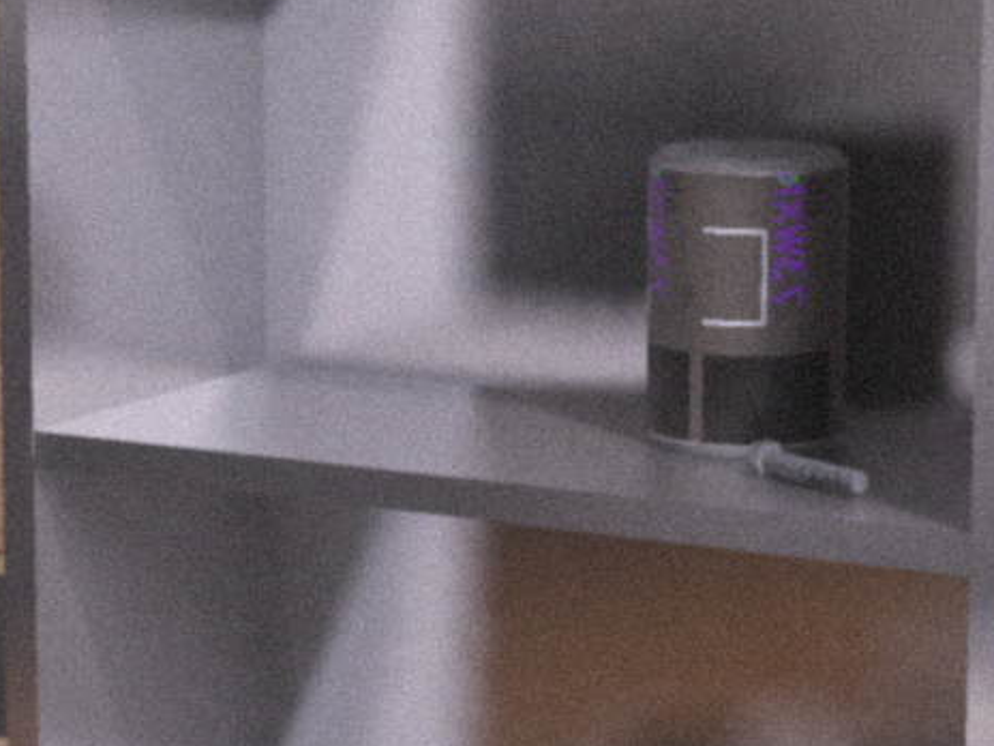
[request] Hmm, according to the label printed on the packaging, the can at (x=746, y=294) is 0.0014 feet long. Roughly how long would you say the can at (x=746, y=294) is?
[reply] 0.0014 feet can't be right. It looks like about 0.4 feet.
